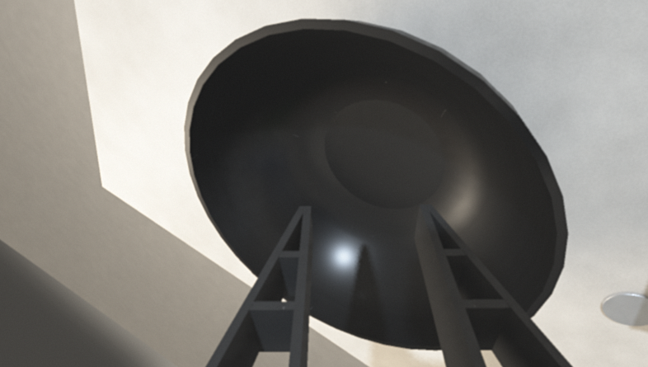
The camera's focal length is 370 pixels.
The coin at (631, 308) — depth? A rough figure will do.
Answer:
18 cm.
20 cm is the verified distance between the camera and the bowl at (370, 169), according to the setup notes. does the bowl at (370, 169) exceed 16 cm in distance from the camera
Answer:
Yes.
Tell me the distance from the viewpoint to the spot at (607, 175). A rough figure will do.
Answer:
15 cm.
